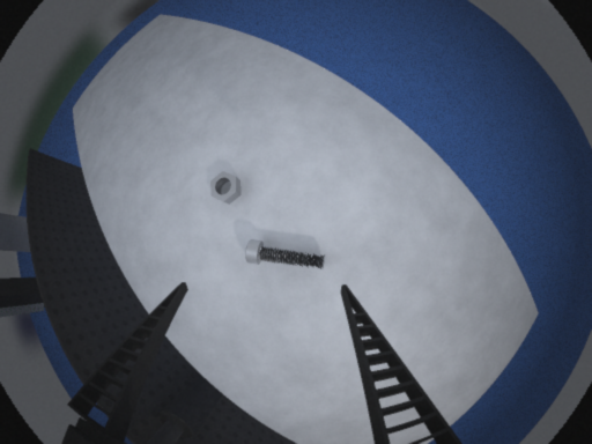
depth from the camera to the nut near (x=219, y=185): 28.3 centimeters
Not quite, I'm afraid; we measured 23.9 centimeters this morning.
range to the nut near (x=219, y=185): 23.9 centimeters
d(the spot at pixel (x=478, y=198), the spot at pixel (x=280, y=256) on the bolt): 101.4 centimeters
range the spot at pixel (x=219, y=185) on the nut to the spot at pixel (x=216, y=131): 8.6 centimeters
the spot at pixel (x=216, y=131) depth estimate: 25.7 centimeters
